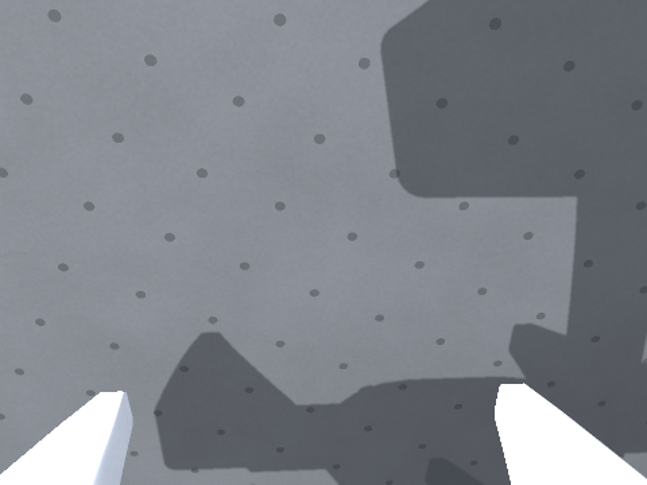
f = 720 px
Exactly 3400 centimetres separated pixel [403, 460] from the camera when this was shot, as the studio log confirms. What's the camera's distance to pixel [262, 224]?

13.9 centimetres.

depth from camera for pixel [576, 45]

12.2 centimetres.

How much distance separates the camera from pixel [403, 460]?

I think there's been a mix-up: it looks like 18.3 centimetres, not 3400 centimetres.

